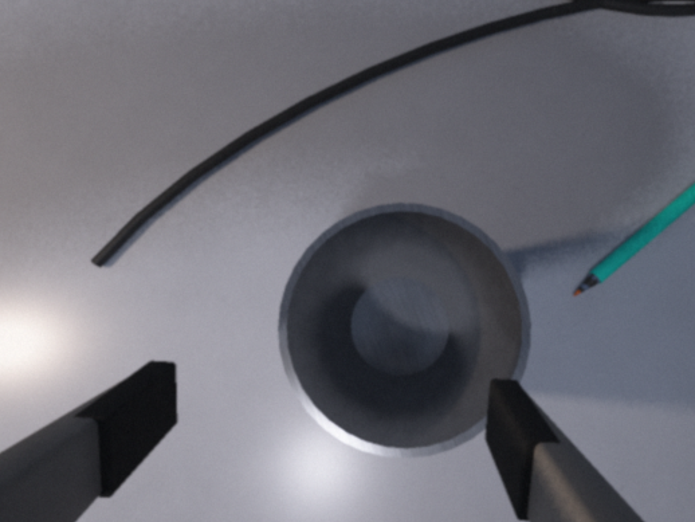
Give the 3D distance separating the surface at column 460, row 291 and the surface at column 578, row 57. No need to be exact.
It's about 0.17 m.
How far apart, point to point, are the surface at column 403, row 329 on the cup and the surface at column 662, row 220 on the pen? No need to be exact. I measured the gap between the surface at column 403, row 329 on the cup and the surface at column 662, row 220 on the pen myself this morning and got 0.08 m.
It comes to 0.08 m.
